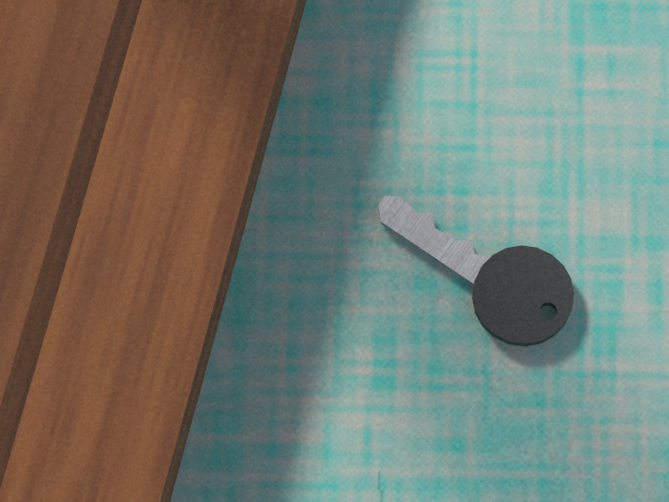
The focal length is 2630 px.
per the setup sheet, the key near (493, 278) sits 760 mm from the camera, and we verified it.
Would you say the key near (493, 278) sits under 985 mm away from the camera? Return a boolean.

true

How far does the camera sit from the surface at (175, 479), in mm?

approximately 748 mm

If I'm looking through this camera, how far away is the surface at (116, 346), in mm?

approximately 737 mm

